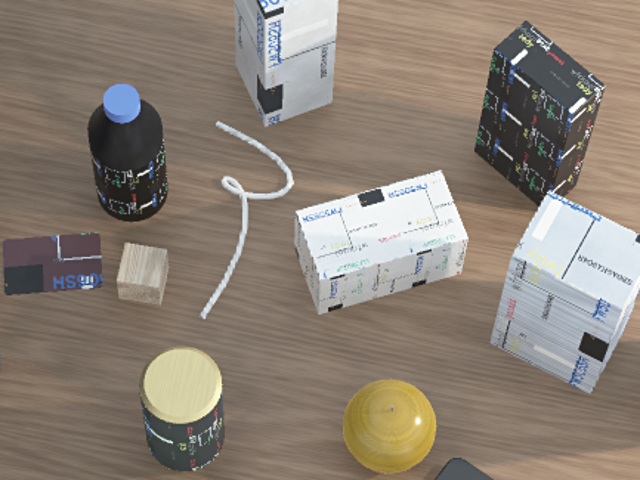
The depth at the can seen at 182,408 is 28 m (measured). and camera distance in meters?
That 28 m doesn't fit this picture. I'd estimate 1.64 m.
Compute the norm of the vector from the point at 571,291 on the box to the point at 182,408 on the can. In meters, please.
about 0.32 m
